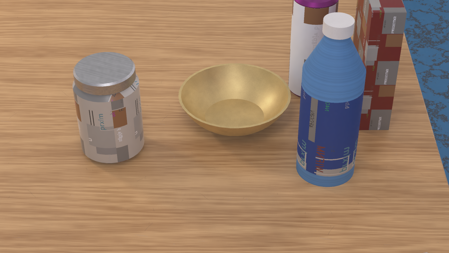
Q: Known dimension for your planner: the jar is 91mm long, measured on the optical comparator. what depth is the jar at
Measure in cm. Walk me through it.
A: Real size ≈ 9.1 cm (from the question)
Edge pixels: (102, 52), (113, 163)
Size in pixels = √((113 − 102)² + (163 − 52)²) = 112 px
Focal length ≈ 780 px
Depth = focal length × real size ÷ size in pixels = 780 × 9.1 ÷ 112 = 63.4 cm
